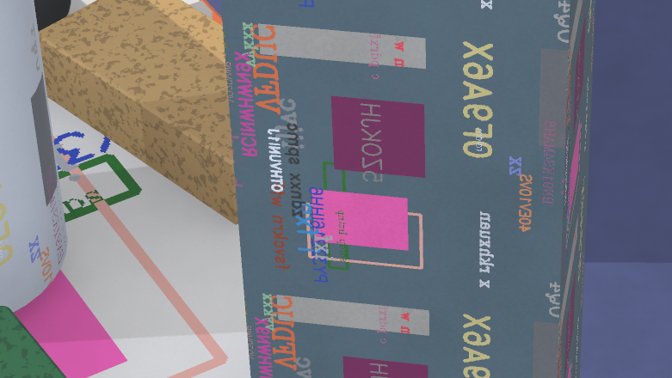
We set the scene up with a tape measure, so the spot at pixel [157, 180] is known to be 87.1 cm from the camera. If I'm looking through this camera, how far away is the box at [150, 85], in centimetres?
About 86.6 cm.

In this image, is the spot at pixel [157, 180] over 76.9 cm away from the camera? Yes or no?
Yes.

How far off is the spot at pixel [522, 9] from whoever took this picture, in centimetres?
About 57.9 cm.

